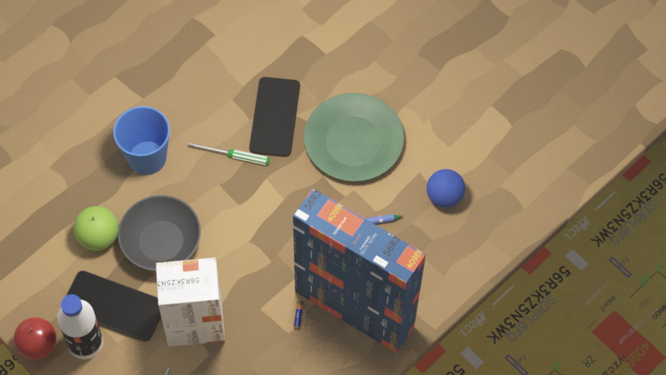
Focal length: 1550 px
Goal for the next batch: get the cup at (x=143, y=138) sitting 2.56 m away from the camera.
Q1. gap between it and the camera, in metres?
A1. 2.55

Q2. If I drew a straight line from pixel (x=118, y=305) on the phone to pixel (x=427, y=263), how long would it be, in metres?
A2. 0.49

